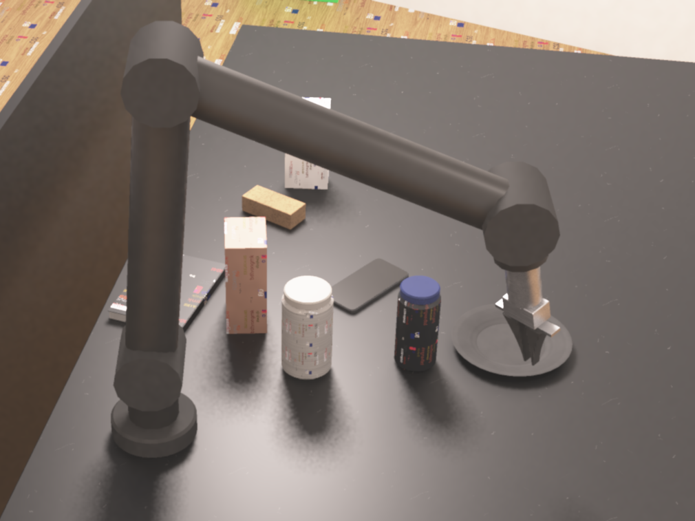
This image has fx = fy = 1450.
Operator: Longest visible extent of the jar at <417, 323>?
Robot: approx. 0.15 meters
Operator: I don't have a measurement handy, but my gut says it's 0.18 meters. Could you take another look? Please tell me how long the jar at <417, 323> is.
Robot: approx. 0.15 meters
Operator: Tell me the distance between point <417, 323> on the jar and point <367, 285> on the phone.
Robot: approx. 0.25 meters
